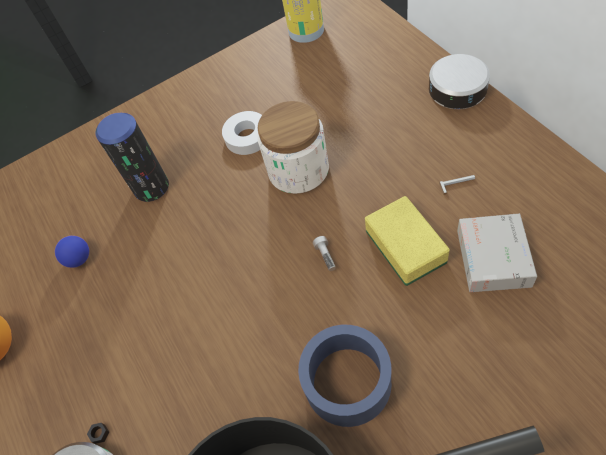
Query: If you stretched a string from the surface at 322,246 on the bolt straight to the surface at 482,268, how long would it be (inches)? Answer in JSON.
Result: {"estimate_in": 8}
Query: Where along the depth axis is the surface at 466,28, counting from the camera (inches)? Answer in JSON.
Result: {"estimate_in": 41}
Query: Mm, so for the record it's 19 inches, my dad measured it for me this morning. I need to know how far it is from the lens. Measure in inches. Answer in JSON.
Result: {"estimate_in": 19}
